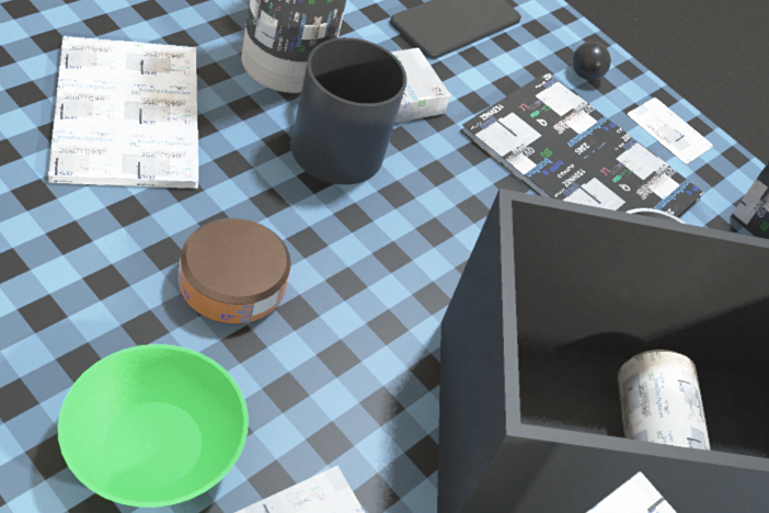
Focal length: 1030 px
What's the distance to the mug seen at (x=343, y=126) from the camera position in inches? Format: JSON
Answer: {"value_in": 34.7}
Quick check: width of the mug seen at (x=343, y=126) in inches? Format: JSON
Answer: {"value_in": 3.3}
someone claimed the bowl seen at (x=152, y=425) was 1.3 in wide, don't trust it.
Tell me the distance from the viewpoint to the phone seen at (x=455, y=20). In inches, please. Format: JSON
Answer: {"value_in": 44.6}
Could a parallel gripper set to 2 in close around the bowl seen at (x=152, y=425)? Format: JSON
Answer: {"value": false}
